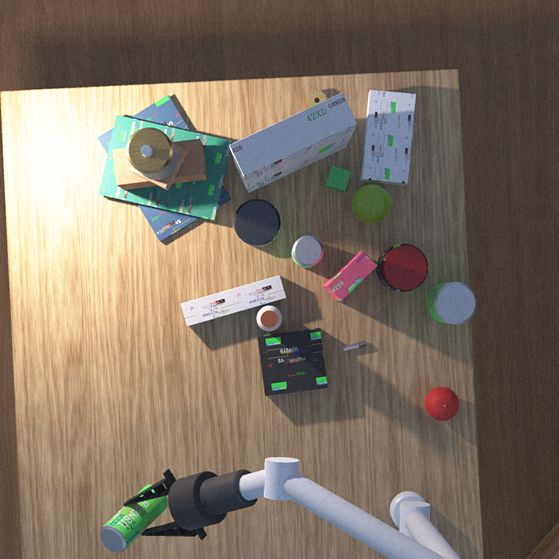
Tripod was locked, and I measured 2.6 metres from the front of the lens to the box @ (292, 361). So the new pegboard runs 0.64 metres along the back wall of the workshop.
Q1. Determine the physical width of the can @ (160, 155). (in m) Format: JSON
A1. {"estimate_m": 0.1}

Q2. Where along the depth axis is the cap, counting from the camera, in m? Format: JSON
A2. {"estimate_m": 2.3}

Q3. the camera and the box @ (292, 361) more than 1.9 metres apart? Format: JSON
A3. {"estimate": true}

